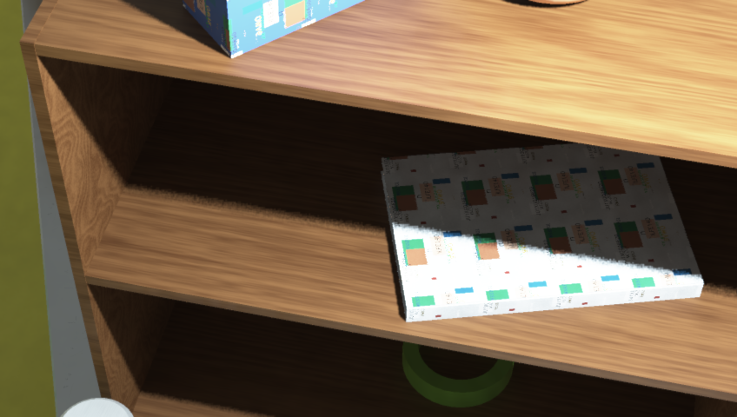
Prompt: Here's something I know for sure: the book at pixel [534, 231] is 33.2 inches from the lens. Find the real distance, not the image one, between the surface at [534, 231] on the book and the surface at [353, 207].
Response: I get 4.5 inches.

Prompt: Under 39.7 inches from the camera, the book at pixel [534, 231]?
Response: yes

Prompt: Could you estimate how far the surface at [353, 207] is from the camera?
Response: It's 34.3 inches away.

